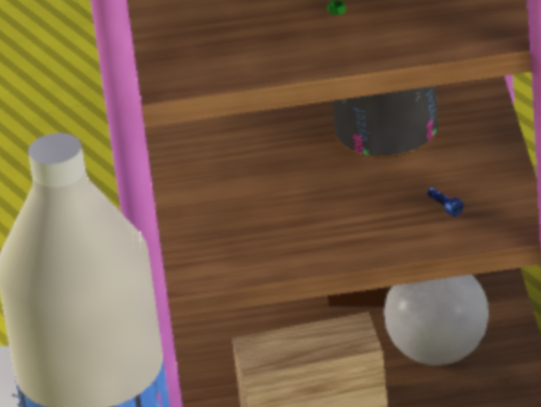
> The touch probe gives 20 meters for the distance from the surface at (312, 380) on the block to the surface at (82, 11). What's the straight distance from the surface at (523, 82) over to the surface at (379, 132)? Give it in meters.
0.37 meters
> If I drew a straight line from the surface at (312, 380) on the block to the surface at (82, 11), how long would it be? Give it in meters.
That 20 meters doesn't fit this picture. I'd estimate 0.58 meters.
